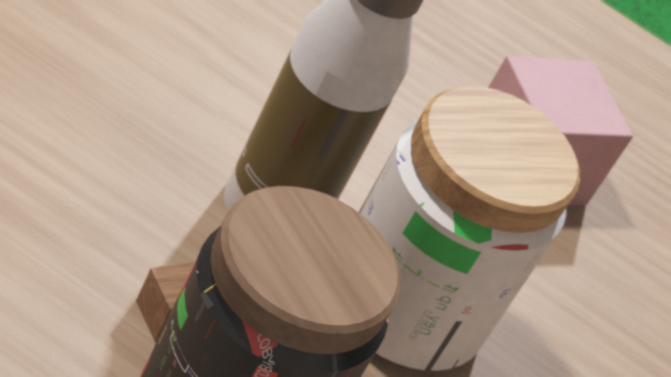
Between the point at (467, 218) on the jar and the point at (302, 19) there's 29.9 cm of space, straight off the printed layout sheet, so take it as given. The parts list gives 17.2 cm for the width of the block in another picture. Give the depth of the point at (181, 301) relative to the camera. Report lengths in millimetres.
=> 856 millimetres from the camera.
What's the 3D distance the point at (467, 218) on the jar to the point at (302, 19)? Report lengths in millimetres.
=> It's 299 millimetres.
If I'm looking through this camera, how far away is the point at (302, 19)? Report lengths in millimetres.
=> Depth: 1178 millimetres.
